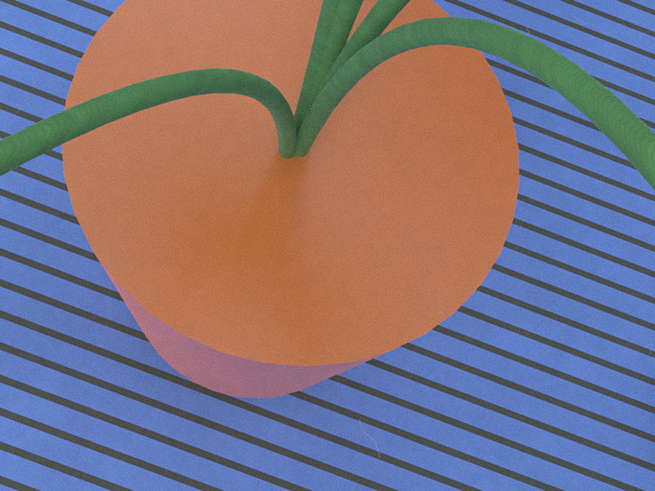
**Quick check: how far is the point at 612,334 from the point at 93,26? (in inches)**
about 7 inches

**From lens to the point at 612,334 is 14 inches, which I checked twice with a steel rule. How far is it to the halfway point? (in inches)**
7 inches

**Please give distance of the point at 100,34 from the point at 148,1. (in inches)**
about 0.5 inches

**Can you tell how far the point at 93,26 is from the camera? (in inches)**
about 14.3 inches

